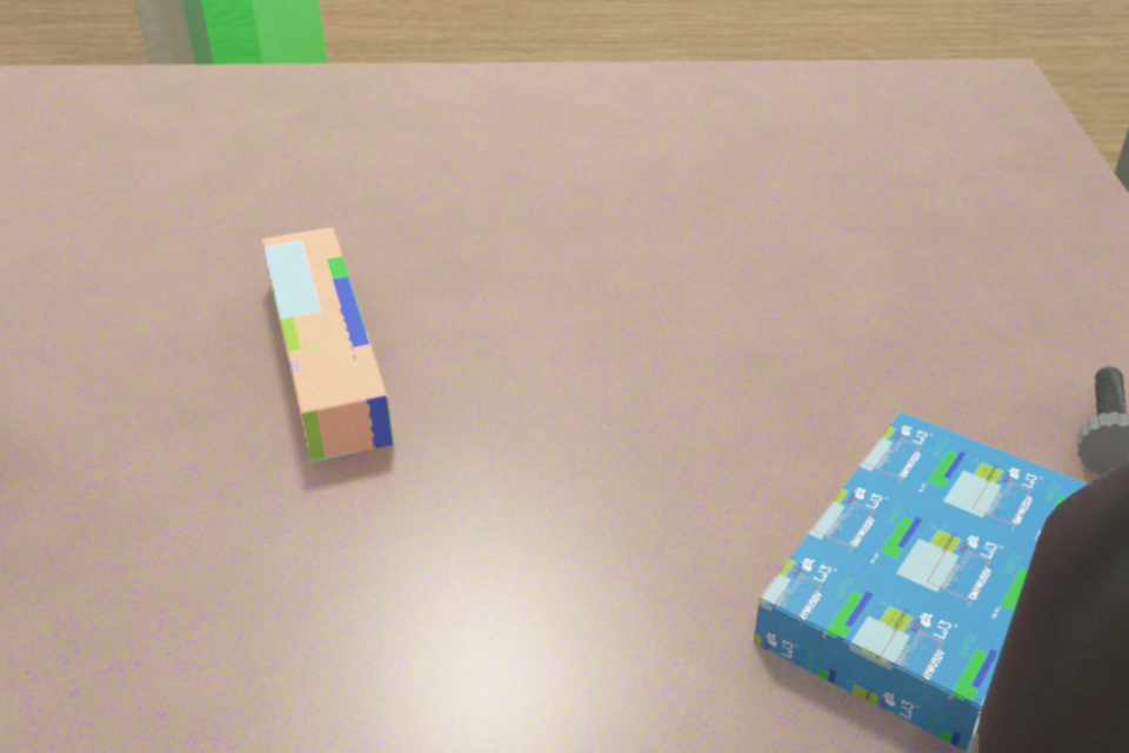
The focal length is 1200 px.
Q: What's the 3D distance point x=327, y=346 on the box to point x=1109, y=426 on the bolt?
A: 44.8 cm
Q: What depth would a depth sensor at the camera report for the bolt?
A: 66 cm
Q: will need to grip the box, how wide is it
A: 4.9 cm
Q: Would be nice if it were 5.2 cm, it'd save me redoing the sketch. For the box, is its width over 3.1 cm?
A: yes
